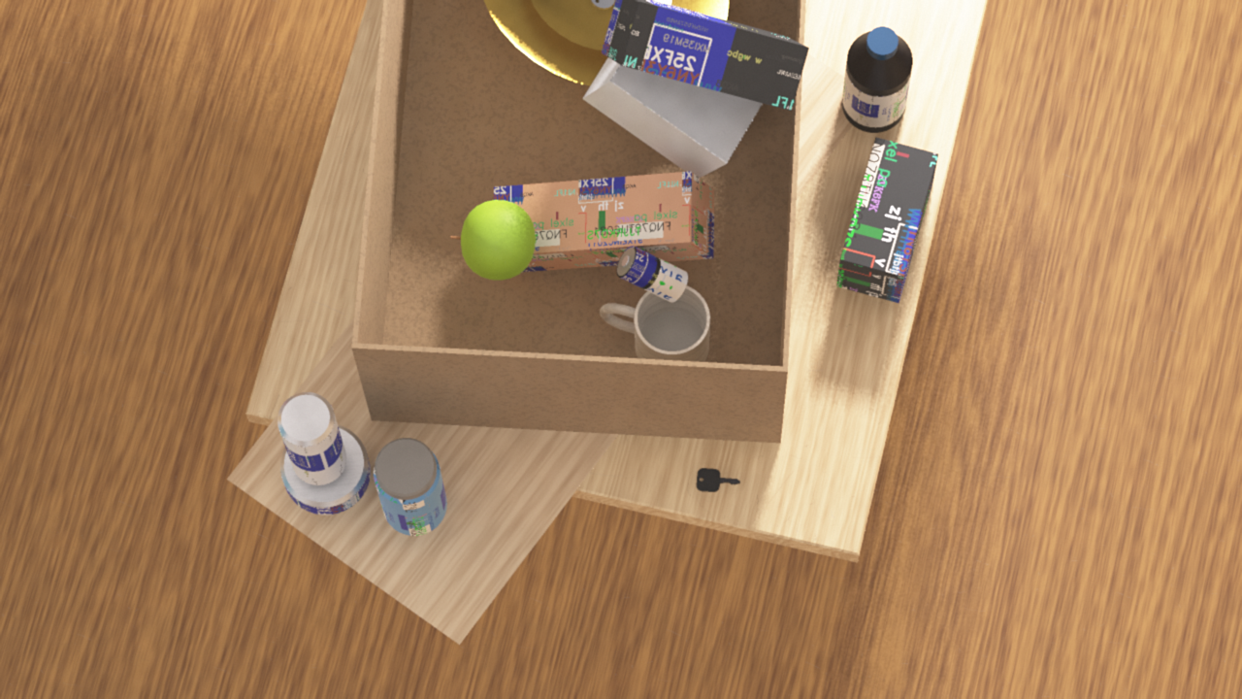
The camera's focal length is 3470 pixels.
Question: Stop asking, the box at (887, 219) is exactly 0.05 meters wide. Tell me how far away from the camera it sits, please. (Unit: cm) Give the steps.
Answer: Physical size = 5.0 cm (from the question)
Edges: (855, 210), (919, 229)
Size in pixels = sqrt((919 - 855)^2 + (229 - 210)^2) = 67 px
Depth = focal length * physical size / size in pixels = 3470 * 5.0 / 67 = 259.0 cm
